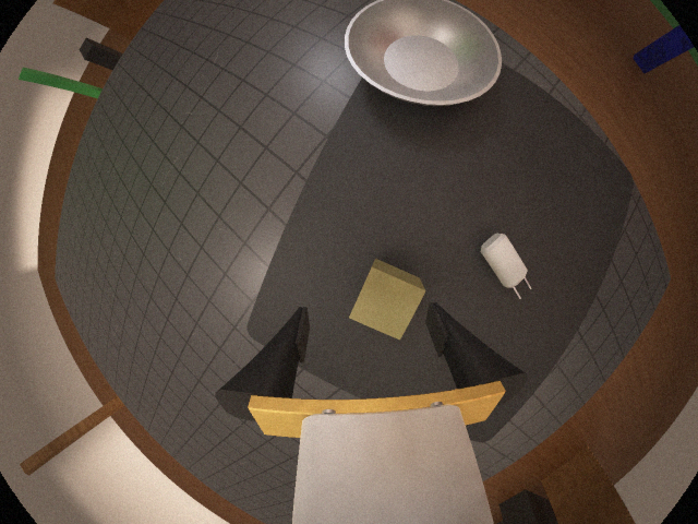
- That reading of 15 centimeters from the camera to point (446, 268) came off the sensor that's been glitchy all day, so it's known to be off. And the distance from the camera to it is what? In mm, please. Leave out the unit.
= 197
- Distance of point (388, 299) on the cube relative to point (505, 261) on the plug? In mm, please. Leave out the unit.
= 96
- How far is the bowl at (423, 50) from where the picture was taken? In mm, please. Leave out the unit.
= 164
